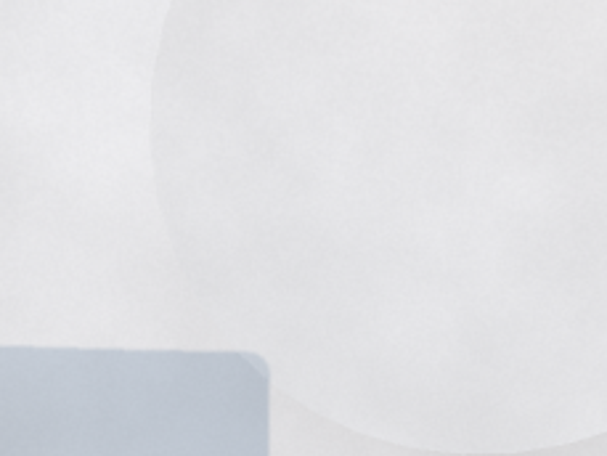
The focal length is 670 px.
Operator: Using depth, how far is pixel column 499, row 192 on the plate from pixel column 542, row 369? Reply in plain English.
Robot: 37 mm or so.
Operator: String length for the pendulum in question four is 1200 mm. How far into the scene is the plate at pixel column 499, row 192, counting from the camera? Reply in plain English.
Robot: Approximately 122 mm.
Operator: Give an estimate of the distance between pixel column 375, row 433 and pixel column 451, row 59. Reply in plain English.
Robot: That's roughly 74 mm.
